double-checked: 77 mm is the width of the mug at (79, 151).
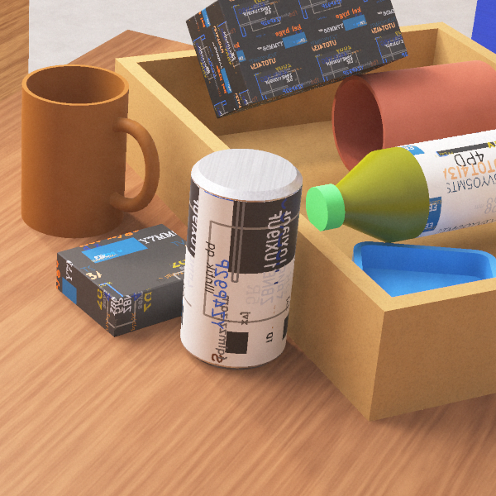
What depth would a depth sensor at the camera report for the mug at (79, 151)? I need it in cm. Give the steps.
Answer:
True size = 7.7 cm (your figure)
Edges: (21, 151), (156, 151)
Size in the image = 156 - 21 = 135 px
Focal length: about 1490 px
Depth = focal length * true size / size in the image = 1490 * 7.7 / 135 = 85.0 cm
